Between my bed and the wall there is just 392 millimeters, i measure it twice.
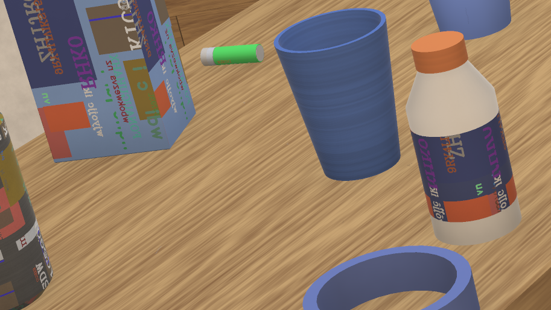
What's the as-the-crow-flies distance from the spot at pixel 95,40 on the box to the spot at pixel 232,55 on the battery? 175 millimeters
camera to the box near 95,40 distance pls 1290 millimeters
